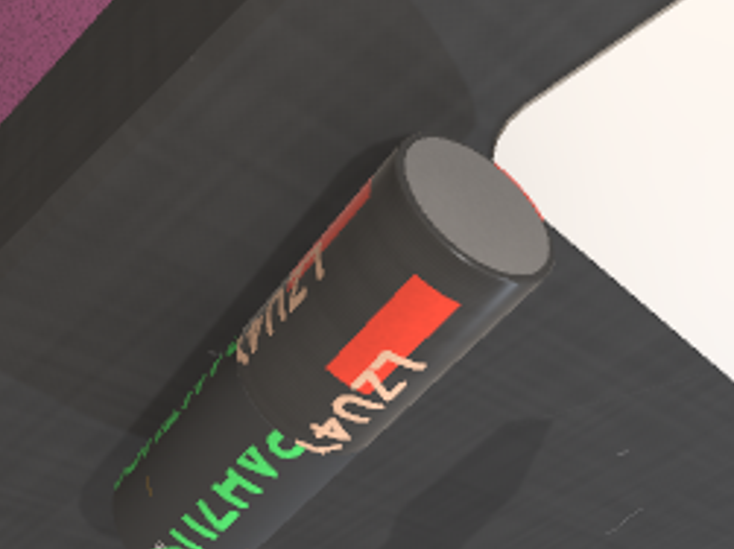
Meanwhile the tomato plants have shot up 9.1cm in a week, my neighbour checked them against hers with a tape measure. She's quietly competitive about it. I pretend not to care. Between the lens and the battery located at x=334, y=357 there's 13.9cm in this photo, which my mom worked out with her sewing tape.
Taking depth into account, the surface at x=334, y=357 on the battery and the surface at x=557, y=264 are 4.7cm apart.
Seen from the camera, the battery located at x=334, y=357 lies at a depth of 13.9cm.
